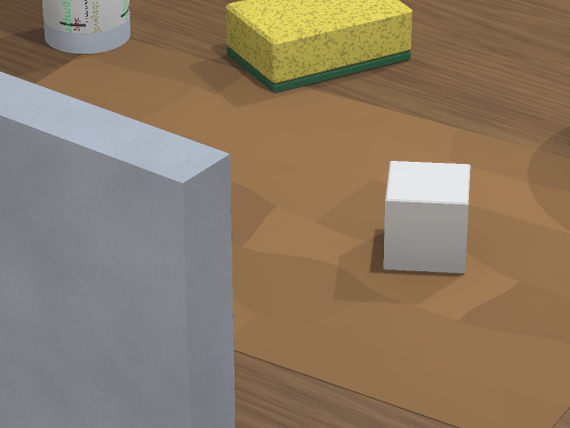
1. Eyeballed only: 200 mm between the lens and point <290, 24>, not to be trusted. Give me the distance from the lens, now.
1382 mm.
